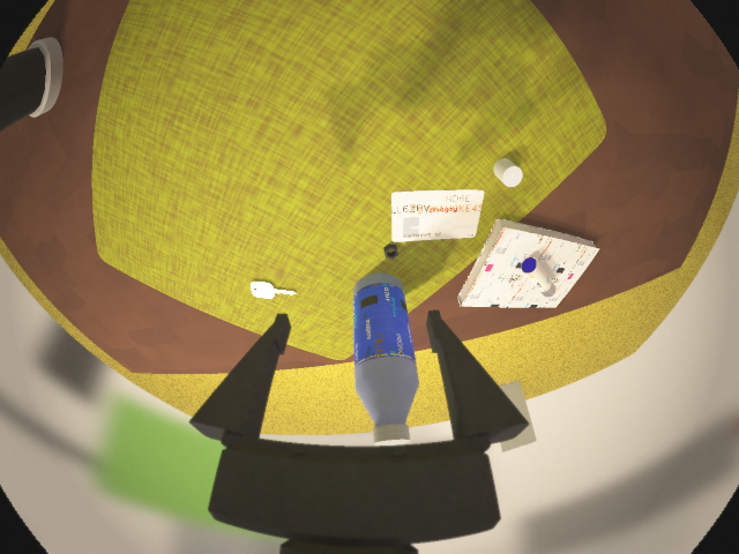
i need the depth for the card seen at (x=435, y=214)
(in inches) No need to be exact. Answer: 9 in.
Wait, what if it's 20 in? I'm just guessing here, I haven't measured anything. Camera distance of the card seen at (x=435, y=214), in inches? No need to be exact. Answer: 9 in.
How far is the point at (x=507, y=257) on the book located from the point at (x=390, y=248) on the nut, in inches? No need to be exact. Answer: 5 in.
